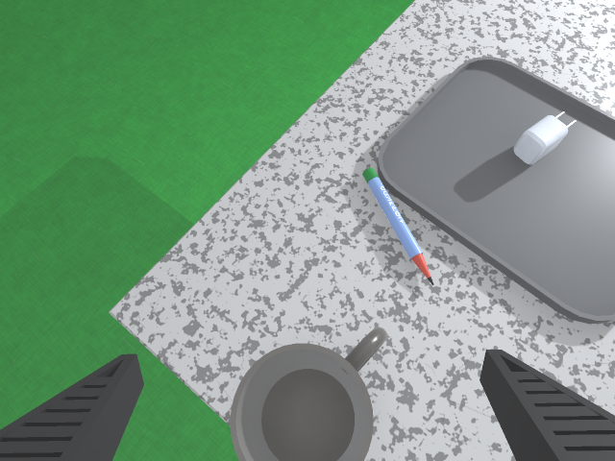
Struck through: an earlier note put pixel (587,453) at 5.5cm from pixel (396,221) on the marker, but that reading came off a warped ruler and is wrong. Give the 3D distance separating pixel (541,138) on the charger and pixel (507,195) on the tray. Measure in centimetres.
About 5.4cm, straight-line.
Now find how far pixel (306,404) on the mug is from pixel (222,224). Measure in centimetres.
About 16.9cm apart.
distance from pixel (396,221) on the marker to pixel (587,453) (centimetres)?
Roughly 28.3cm.
